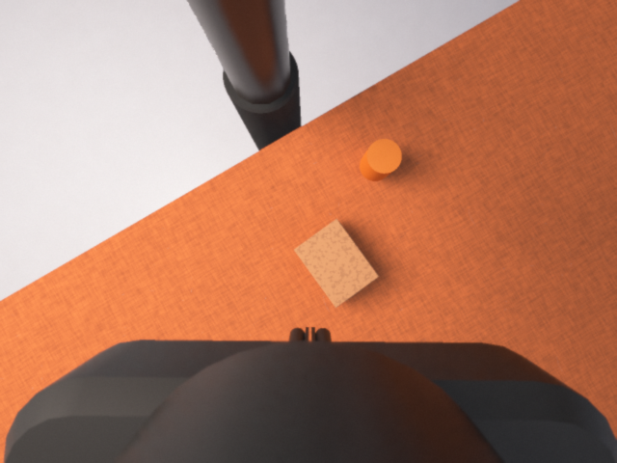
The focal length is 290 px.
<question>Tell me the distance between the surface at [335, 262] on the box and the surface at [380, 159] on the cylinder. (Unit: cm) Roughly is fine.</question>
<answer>Approximately 12 cm.</answer>
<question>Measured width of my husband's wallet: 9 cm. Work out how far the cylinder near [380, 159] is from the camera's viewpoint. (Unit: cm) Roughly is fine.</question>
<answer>Approximately 32 cm.</answer>
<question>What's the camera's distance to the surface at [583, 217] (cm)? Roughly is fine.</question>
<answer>Approximately 36 cm.</answer>
